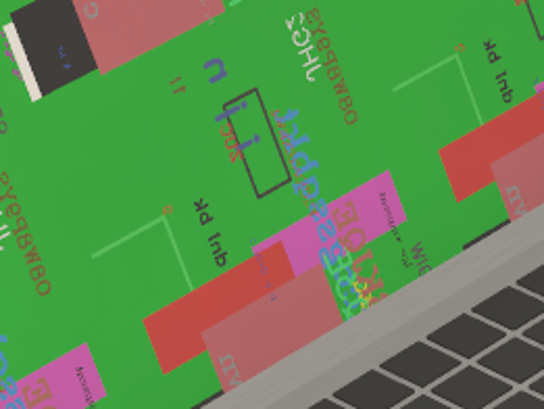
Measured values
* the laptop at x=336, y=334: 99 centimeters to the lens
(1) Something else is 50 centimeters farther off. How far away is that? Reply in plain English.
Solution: That would be 149 centimeters.
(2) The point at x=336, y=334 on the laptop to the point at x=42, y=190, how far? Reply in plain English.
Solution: From the point at x=336, y=334 on the laptop to the point at x=42, y=190 it is 9.1 centimeters.
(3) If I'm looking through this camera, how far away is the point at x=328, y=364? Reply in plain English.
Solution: The point at x=328, y=364 is at a depth of 98.8 centimeters.
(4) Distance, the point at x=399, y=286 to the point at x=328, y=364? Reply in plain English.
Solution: The distance from the point at x=399, y=286 to the point at x=328, y=364 is 2.9 centimeters.
